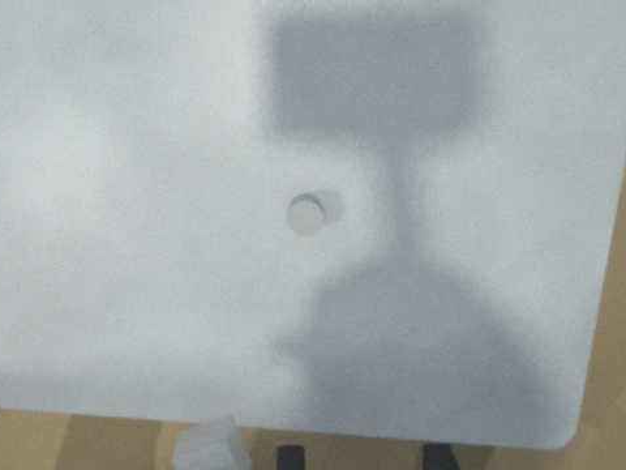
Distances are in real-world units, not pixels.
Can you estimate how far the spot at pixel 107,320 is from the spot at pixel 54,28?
~17.3 cm
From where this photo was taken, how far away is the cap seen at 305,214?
~40.1 cm
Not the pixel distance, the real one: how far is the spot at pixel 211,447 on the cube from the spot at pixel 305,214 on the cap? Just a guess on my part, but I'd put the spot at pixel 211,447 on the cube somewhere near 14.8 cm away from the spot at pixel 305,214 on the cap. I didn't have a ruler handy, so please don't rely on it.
~14.7 cm
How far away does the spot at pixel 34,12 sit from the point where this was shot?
~39.7 cm
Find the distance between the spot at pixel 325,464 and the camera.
~46.3 cm
